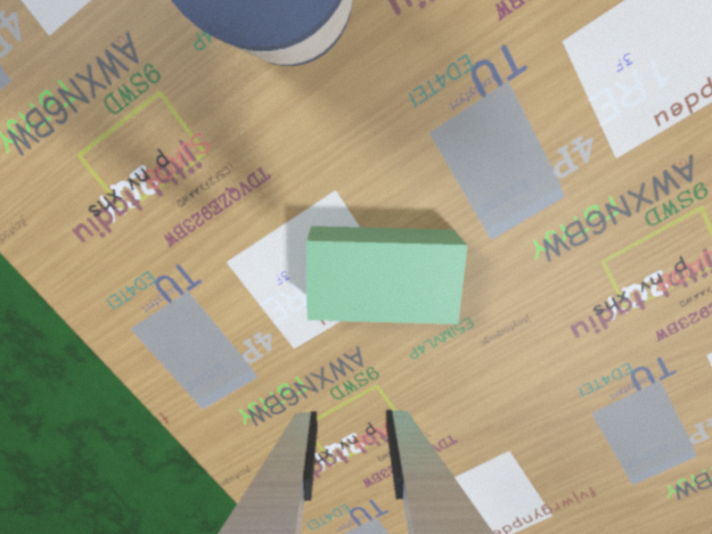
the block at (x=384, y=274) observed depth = 229 millimeters
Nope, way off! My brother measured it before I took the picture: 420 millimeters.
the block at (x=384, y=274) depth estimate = 420 millimeters
